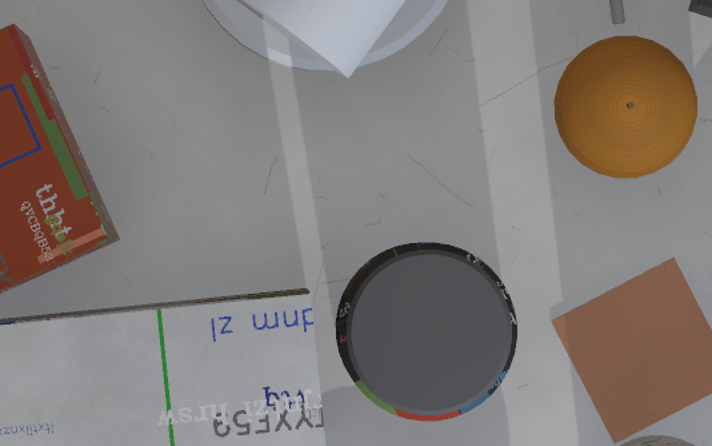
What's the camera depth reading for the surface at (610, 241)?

257 cm

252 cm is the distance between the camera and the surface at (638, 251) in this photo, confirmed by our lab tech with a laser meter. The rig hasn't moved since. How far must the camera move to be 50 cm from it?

202 cm

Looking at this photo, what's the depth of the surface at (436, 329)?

239 cm

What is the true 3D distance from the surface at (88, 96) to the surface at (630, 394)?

26 cm

